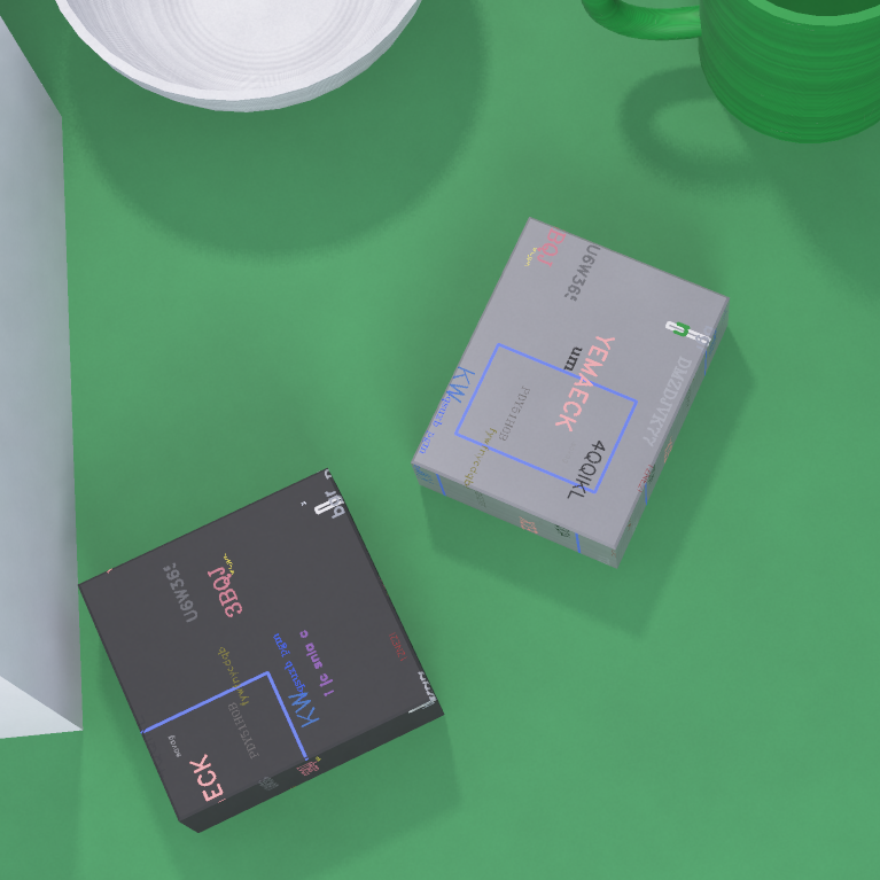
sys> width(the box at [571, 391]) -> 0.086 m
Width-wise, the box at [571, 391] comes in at 0.086 m.
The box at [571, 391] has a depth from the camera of 0.85 m.
